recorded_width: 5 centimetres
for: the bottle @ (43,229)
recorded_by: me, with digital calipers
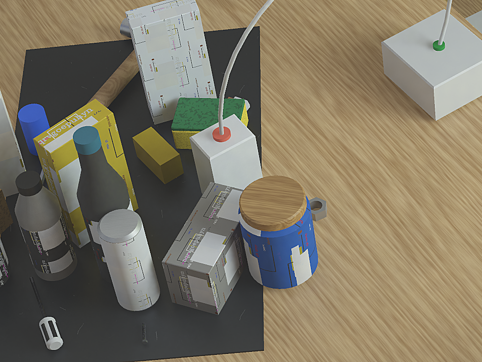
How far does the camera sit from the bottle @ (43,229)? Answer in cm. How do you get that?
Real span = 5.0 cm (given)
Edge pixels: (21, 232), (64, 218)
Span in the image = sqrt((64 - 21)**2 + (232 - 218)**2) = 45 px
Focal length ~ 1620 px
Distance from the camera = focal length * real span / span in the image = 1620 * 5.0 / 45 = 180.0 cm
